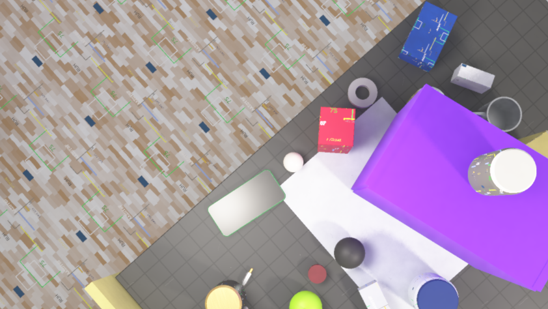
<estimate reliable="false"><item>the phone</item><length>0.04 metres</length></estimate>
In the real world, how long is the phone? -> Approximately 0.16 metres.
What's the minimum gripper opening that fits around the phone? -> 0.08 metres wide.
